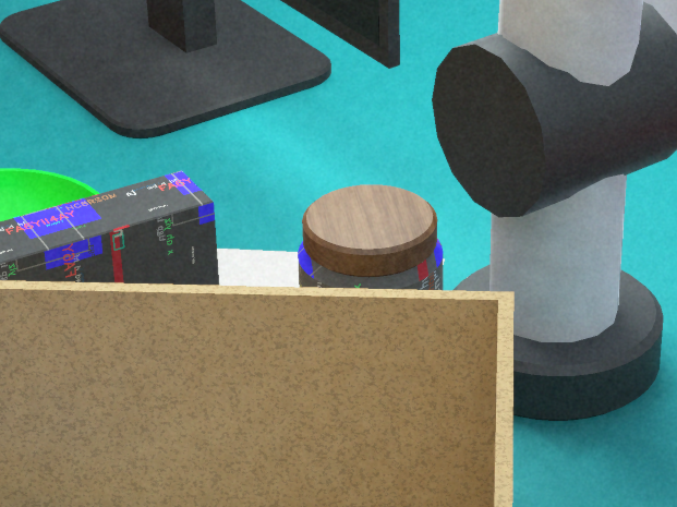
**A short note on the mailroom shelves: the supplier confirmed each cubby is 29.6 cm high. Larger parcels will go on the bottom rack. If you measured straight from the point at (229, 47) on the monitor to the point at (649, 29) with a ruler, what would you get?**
47.9 cm.

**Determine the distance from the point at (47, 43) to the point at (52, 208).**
38.9 cm.

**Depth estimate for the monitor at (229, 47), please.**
135.5 cm.

